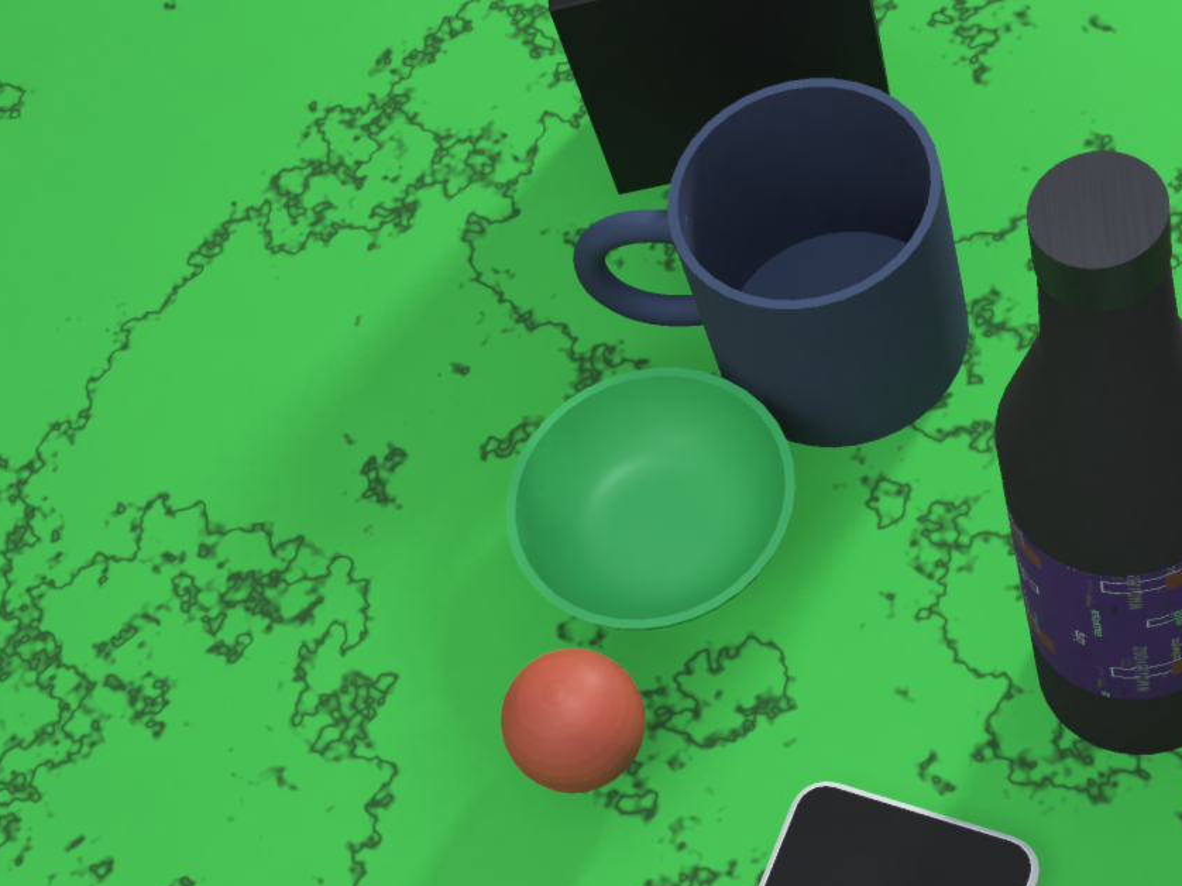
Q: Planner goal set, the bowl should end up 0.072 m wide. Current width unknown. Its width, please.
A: 0.089 m
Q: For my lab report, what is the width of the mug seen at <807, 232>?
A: 0.108 m
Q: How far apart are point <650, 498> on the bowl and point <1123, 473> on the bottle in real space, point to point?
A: 0.229 m
